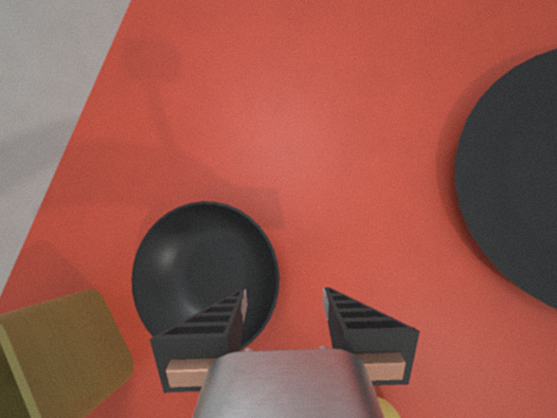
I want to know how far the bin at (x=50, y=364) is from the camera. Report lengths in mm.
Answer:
198 mm.
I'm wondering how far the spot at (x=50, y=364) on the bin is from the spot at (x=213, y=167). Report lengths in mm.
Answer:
226 mm.
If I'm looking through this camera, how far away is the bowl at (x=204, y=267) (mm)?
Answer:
252 mm.
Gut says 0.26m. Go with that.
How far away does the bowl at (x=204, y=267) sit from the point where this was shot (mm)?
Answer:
252 mm.
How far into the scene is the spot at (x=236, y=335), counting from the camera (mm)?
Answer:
126 mm.
